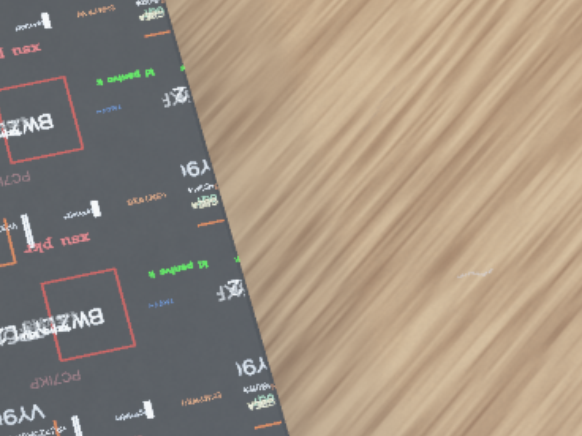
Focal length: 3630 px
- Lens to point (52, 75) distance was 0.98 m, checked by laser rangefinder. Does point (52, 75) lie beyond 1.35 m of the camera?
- no
